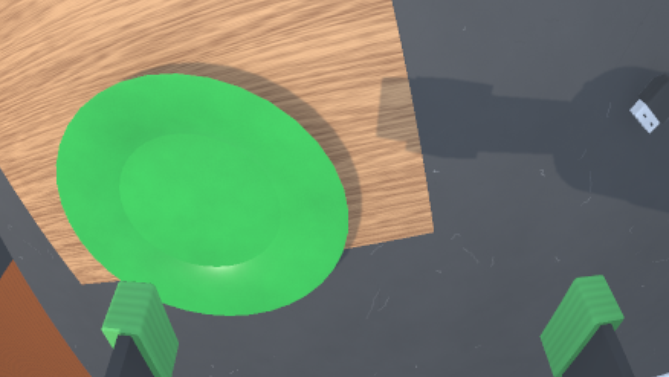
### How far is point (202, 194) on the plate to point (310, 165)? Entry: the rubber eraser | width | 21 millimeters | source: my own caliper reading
They're about 66 millimeters apart.

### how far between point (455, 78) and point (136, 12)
roughly 153 millimeters

